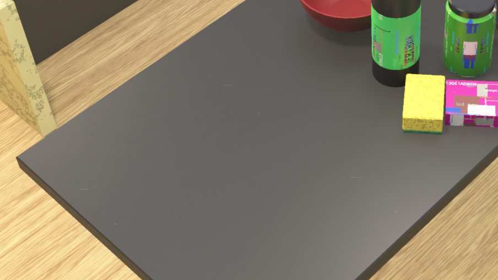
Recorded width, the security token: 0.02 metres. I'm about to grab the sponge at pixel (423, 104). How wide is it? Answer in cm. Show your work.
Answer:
Depth ≈ 154.9 cm
Edge pixels: (404, 103), (443, 105)
Apparent span = √((443 - 404)² + (105 - 103)²) = 39 px
Focal length ≈ 1020 px
Real span = depth · apparent span / focal length = 154.9 · 39 / 1020 = 5.9 cm
